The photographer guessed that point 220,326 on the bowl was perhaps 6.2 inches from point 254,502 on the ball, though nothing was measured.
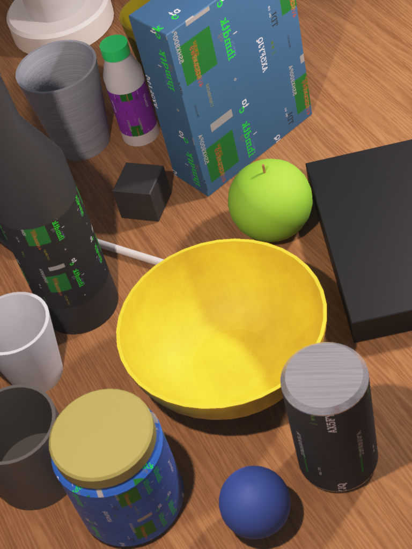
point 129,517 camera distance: 31.5 inches
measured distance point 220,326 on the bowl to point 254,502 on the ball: 8.6 inches
